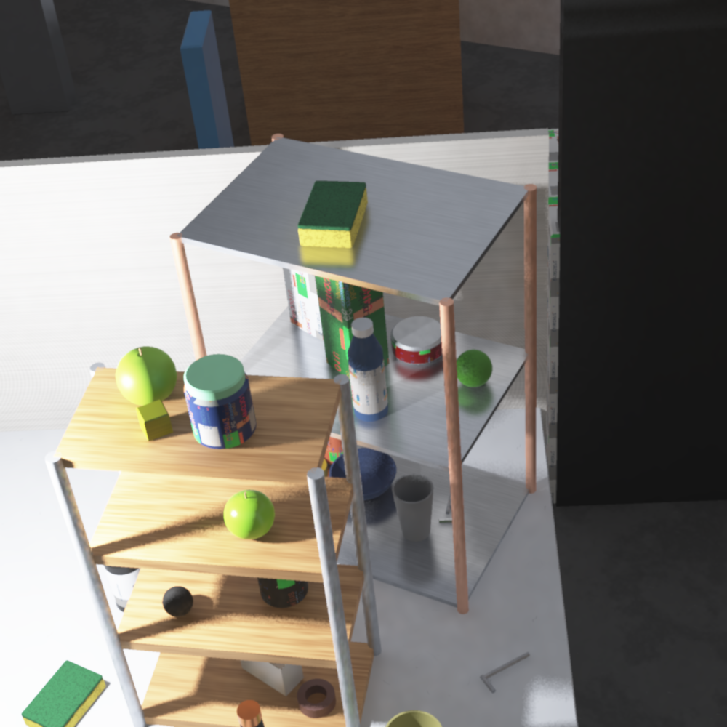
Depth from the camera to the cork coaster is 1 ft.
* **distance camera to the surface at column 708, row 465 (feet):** 10
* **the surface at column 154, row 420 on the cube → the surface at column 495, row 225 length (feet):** 2
